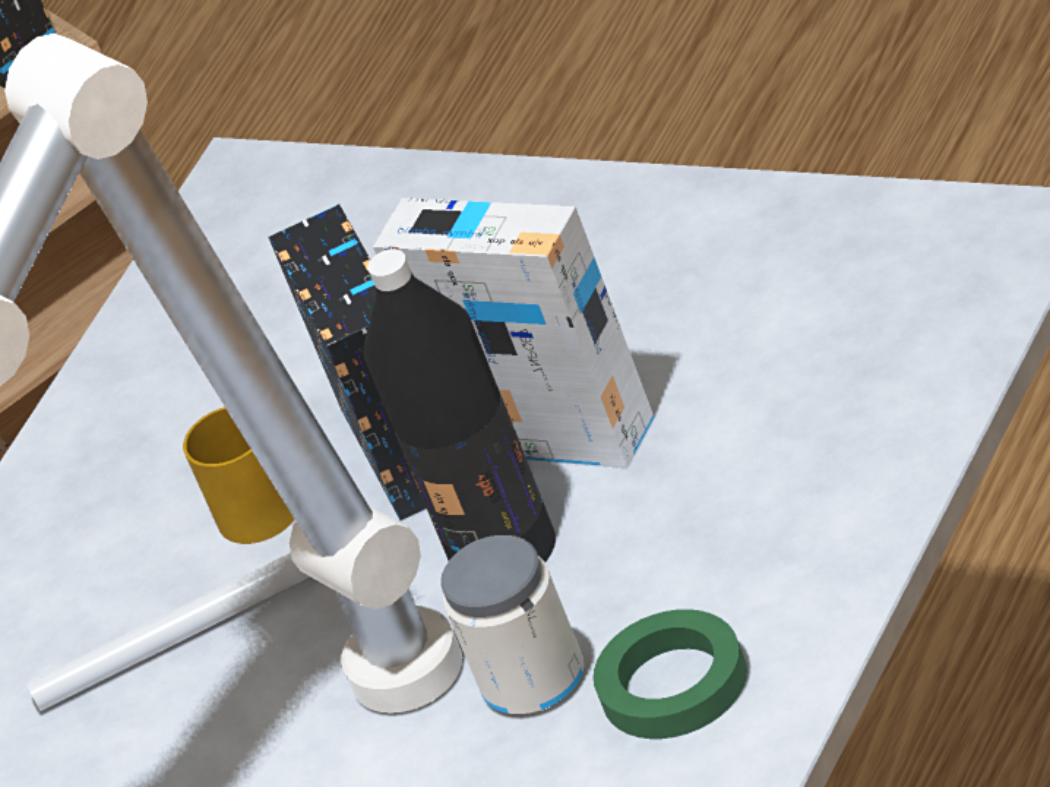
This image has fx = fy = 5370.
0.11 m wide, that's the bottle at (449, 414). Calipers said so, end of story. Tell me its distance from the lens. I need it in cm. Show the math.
Real size = 11.0 cm (from the question)
Opposite edges: (396, 434), (499, 392)
Apparent size = √((499 - 396)² + (434 - 392)²) = 111 px
Depth = focal length · real size / apparent size = 5370 · 11.0 / 111 = 532.2 cm
